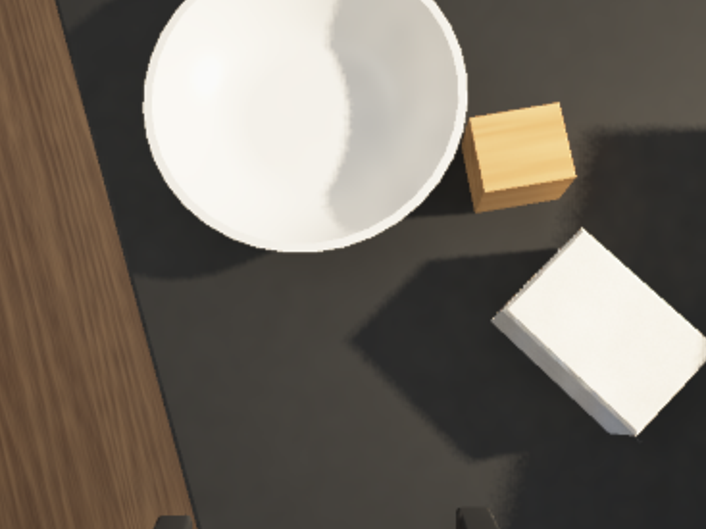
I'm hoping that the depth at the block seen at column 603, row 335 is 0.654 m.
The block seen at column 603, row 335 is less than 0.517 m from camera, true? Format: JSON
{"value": true}
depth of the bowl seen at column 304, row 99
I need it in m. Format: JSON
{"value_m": 0.301}
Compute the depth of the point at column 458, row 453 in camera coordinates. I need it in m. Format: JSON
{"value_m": 0.279}
